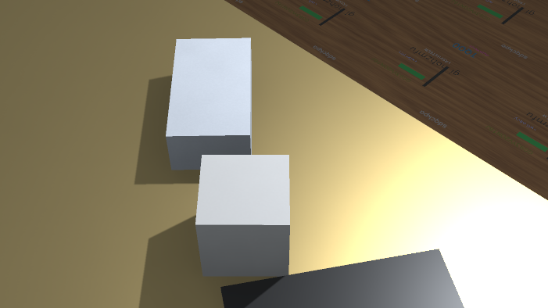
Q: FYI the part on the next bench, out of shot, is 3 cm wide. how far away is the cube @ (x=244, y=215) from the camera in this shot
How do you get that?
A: Physical size ≈ 5.0 cm
Endpoints: (242, 155), (242, 276)
Size in pixels = 276 - 155 = 121 px
Focal length ≈ 710 px
Distance from the camera = focal length · physical size / size in pixels = 710 · 5.0 / 121 = 29.3 cm
